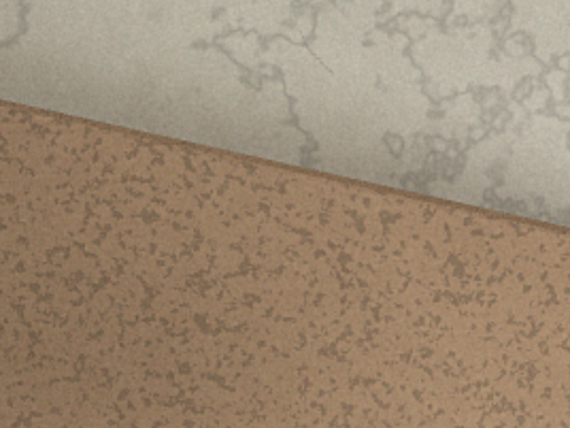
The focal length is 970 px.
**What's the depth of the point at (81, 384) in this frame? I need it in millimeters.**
201

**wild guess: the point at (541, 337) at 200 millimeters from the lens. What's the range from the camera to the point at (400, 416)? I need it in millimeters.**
200

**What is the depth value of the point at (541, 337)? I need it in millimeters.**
198

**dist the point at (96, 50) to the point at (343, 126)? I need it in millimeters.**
74

